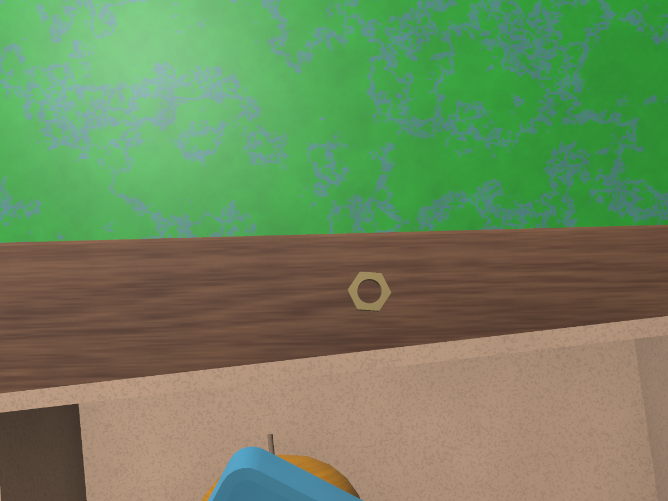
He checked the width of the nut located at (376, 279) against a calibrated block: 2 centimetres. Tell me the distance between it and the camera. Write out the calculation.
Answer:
True size = 2.0 cm (as stated)
Endpoints: (353, 280), (385, 301)
Size in pixels = √((385 - 353)² + (301 - 280)²) = 38 px
Focal length ≈ 940 px
Distance from the camera = focal length × true size / size in pixels = 940 × 2.0 / 38 = 49.5 cm
